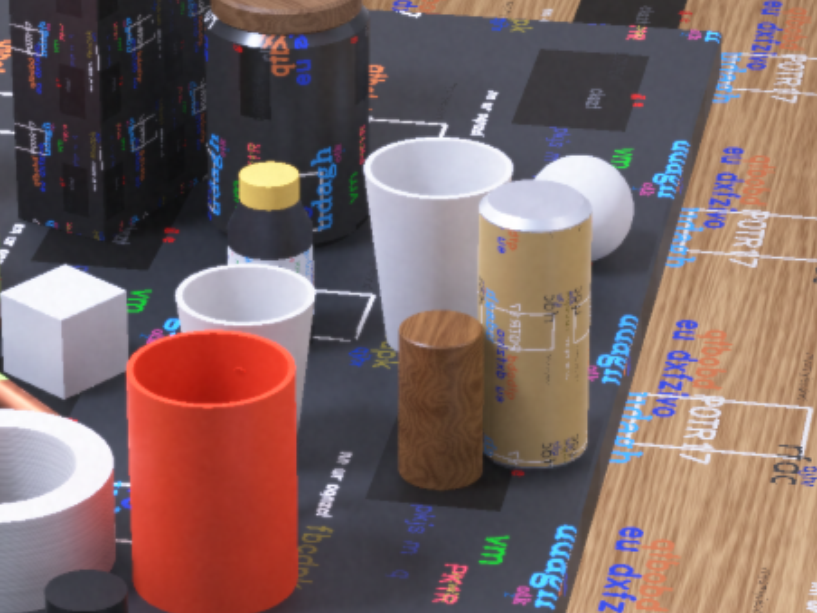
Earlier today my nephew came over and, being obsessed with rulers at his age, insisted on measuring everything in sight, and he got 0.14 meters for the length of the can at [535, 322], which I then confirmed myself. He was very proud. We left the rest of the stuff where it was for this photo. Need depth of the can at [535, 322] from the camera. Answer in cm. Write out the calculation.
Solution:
True size = 14.0 cm, as given
Edge pixels: (530, 471), (536, 180)
Size in the image = sqrt((536 - 530)^2 + (471 - 180)^2) = 291 px
Focal length ≈ 4130 px
Depth = focal length * true size / size in the image = 4130 * 14.0 / 291 = 198.7 cm
